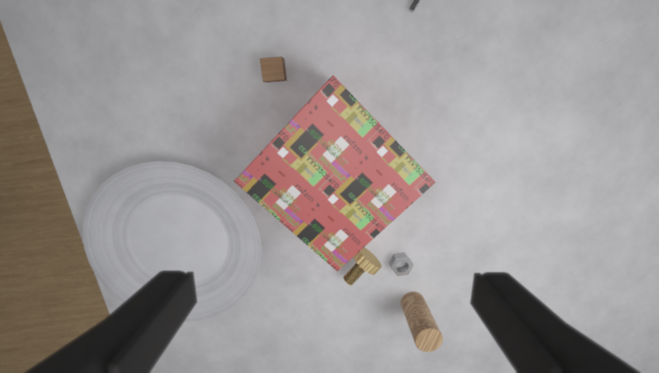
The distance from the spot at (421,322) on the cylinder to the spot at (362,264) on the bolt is 9.7 centimetres.
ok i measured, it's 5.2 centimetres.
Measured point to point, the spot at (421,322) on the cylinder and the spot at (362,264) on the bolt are 5.2 centimetres apart.
